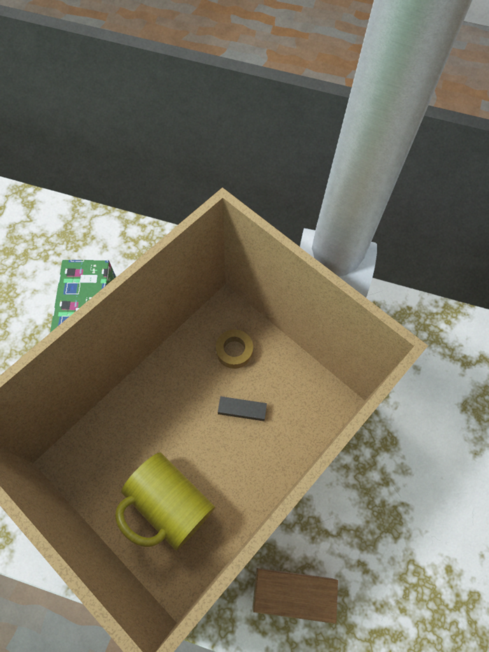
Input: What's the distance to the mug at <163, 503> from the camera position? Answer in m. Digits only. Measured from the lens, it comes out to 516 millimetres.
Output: 0.516
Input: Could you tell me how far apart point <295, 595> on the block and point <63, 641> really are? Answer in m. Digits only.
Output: 0.941
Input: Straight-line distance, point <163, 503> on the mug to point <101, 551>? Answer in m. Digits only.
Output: 0.076
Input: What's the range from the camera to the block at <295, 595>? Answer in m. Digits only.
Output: 0.508
